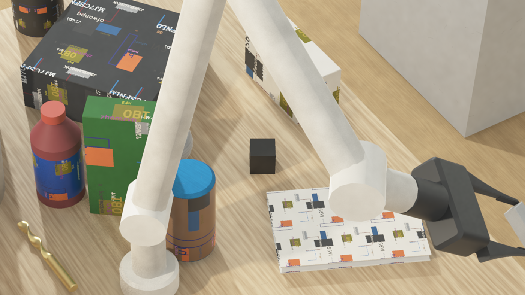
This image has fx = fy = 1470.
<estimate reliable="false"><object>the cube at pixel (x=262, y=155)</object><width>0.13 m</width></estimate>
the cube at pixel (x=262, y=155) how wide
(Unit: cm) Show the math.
Distance: about 189.9 cm
Edge pixels: (249, 156), (275, 156)
Size in the image = 275 - 249 = 26 px
True size = distance * size in the image / focal length = 189.9 * 26 / 1470 = 3.4 cm
